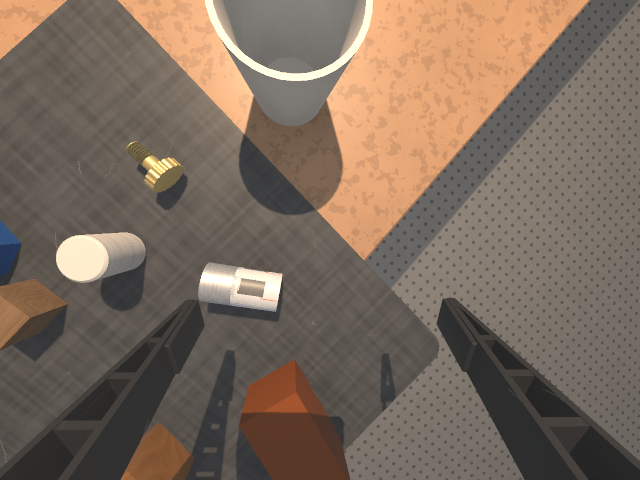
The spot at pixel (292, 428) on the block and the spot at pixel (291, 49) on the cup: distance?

About 244 millimetres

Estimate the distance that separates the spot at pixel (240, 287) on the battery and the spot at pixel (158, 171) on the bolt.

About 86 millimetres

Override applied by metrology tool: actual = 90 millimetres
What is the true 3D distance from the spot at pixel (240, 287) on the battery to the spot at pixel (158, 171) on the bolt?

90 millimetres

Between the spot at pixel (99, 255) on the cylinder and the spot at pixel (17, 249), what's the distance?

About 89 millimetres

